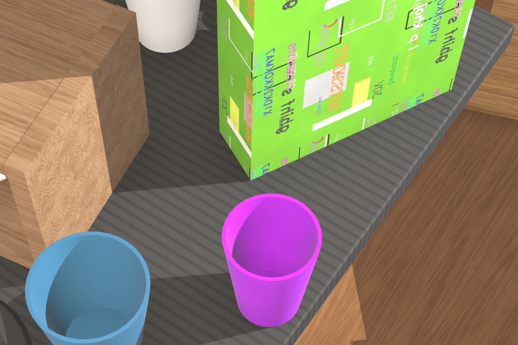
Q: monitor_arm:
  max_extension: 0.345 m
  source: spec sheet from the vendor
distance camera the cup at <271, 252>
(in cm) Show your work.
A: Actual span ≈ 6.9 cm
Opposite edges: (222, 241), (310, 274)
Apparent span = √((310 − 222)² + (274 − 241)²) = 94 px
Focal length ≈ 1150 px
Depth = focal length × actual span ÷ apparent span = 1150 × 6.9 ÷ 94 = 84.4 cm
